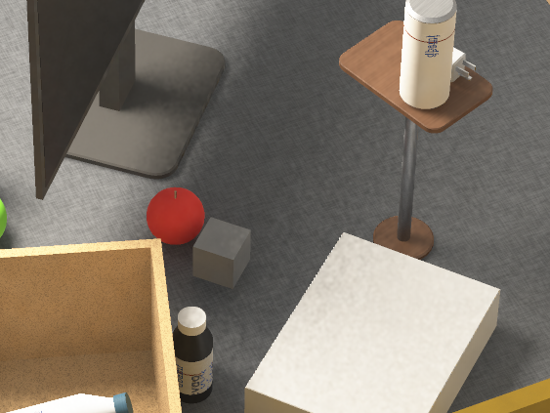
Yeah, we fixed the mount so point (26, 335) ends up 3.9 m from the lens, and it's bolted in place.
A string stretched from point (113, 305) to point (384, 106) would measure 0.6 m.
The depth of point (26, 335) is 3.9 m.
